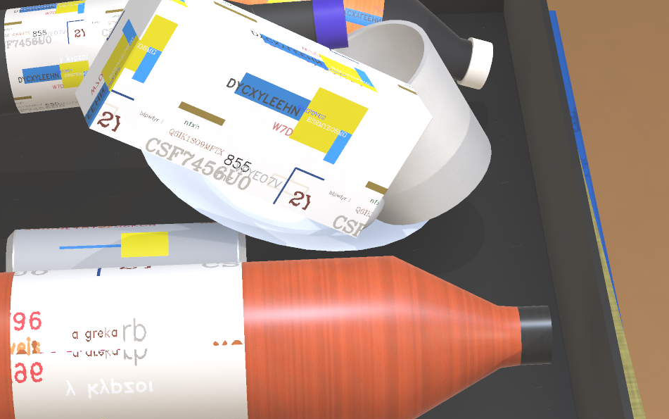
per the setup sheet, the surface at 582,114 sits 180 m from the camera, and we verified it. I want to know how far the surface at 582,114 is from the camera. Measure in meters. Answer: That 180 m doesn't fit this picture. I'd estimate 2.76 m.
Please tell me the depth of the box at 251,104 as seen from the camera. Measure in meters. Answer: 1.27 m
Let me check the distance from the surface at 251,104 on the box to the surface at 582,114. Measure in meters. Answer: 1.53 m
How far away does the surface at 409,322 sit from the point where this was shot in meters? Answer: 1.21 m
